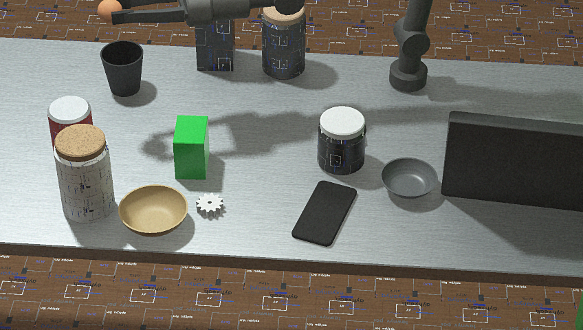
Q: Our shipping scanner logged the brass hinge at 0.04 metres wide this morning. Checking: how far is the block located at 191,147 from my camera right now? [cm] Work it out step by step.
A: Physical size ≈ 6.2 cm
Endpoints: (173, 146), (209, 148)
Size in pixels = √((209 − 173)² + (148 − 146)²) = 36 px
Focal length ≈ 1260 px
Distance from the camera = focal length × physical size / size in pixels = 1260 × 6.2 / 36 = 217.0 cm
